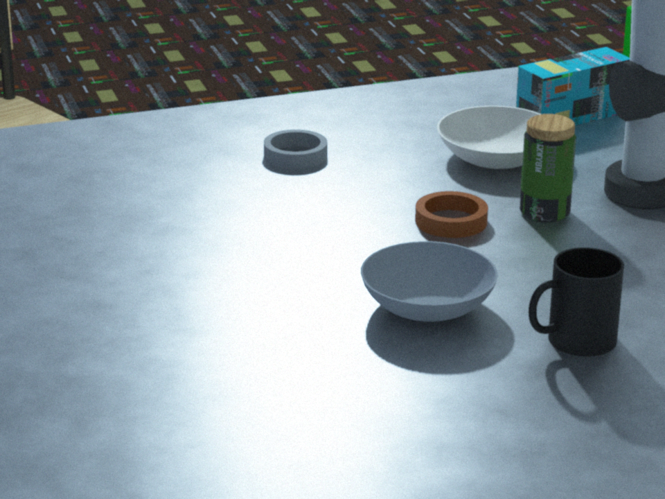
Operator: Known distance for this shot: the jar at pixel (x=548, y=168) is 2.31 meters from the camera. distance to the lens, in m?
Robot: 2.31 meters.
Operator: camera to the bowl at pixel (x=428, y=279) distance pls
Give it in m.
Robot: 2.18 meters.
